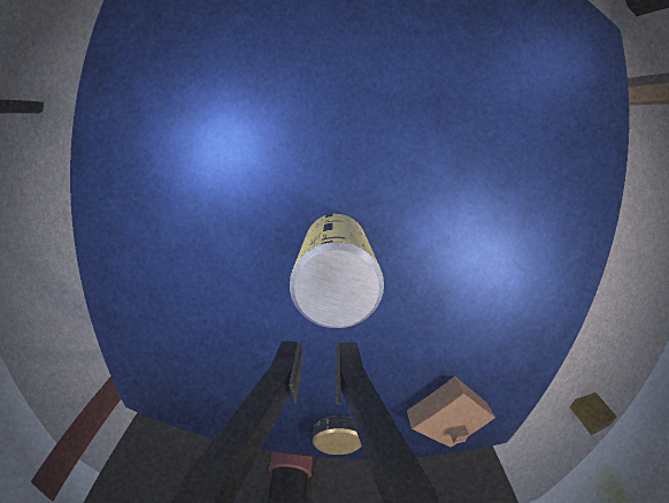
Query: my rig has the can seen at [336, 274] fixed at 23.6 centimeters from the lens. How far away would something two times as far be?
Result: 47.2 centimeters
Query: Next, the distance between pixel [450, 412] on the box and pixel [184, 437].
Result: ~75.3 centimeters
